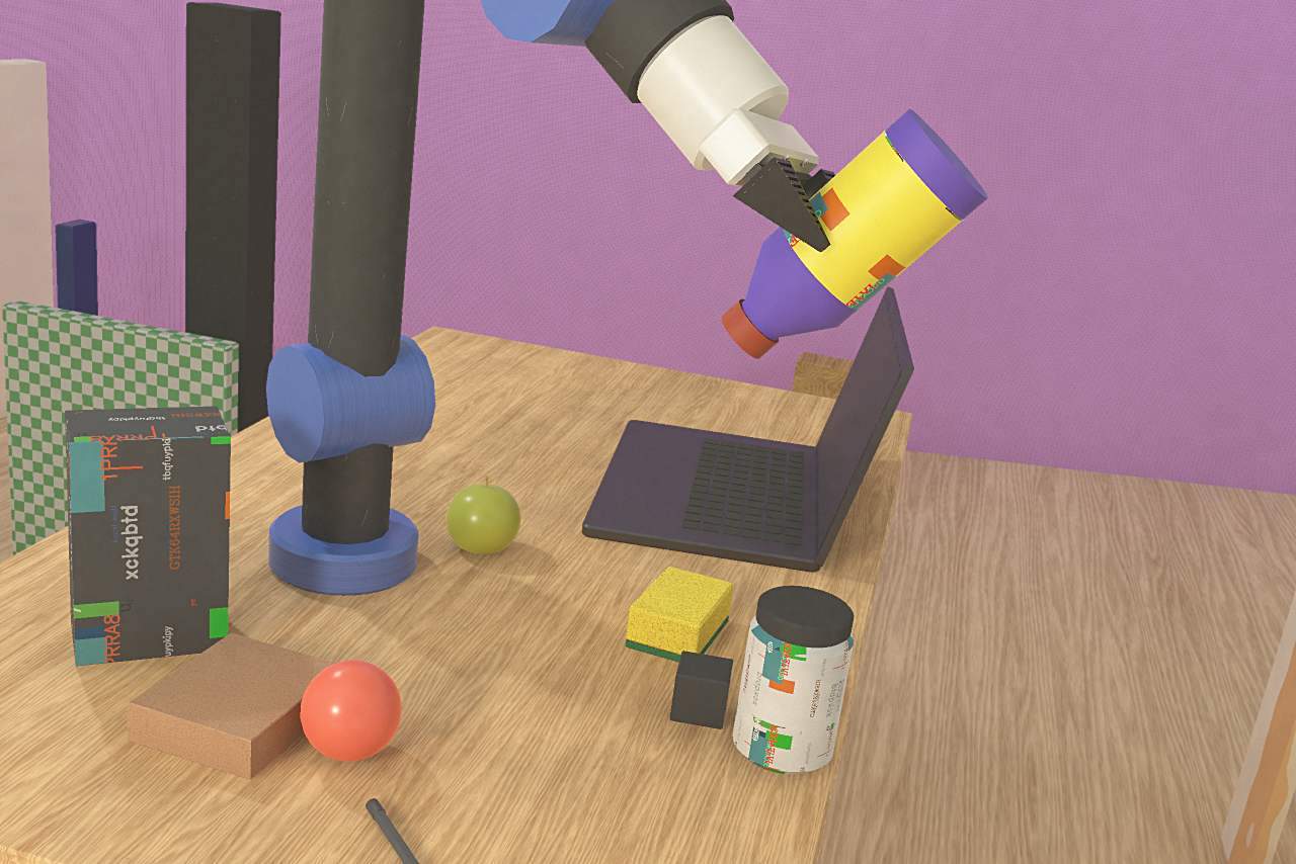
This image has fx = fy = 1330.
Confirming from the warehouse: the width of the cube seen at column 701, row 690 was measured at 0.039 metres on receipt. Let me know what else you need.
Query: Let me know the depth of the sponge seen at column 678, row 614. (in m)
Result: about 1.084 metres
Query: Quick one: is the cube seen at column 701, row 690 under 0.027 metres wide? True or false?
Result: false
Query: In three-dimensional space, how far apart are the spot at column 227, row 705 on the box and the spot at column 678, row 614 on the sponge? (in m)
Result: about 0.364 metres
